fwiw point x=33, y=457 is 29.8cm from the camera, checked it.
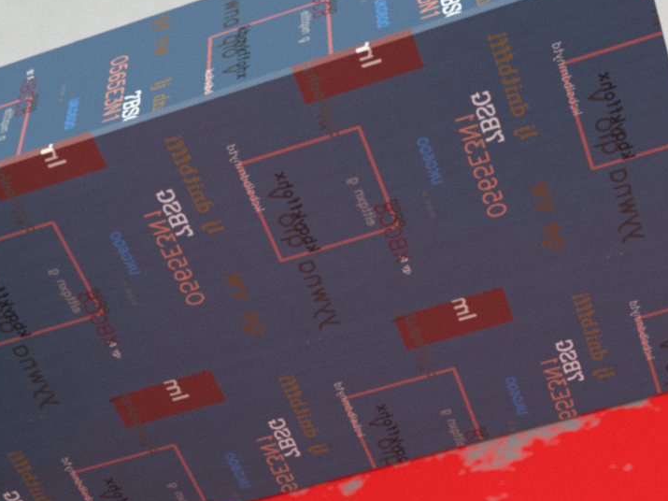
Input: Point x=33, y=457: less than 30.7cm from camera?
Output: yes
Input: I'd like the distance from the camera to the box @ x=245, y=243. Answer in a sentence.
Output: In camera coordinates, the box @ x=245, y=243 has a depth of 27.1cm.
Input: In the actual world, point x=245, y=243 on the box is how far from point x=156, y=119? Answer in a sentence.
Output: The vector from point x=245, y=243 on the box to point x=156, y=119 has a length of 2.8cm.
